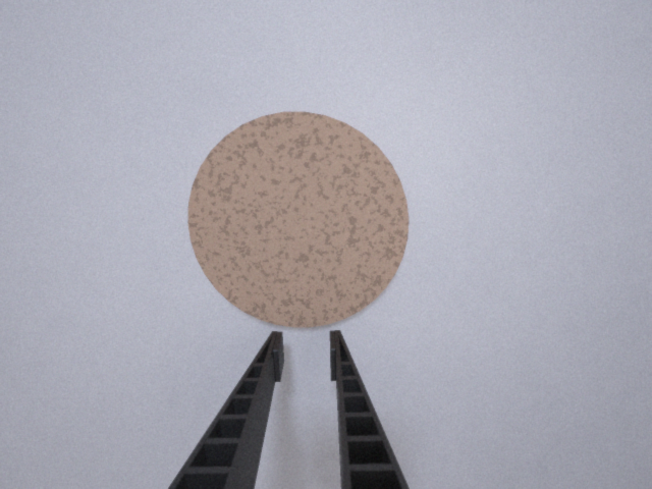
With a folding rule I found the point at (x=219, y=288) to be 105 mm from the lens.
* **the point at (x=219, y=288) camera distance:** 105 mm
